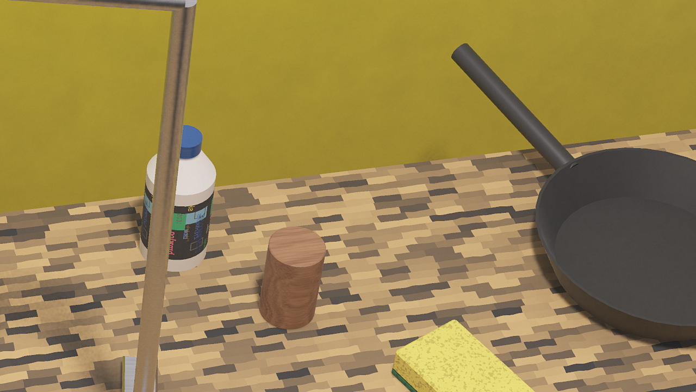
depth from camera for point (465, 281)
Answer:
About 6.2 feet.
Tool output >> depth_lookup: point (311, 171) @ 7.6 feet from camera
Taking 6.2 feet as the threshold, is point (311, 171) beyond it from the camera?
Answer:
Yes.
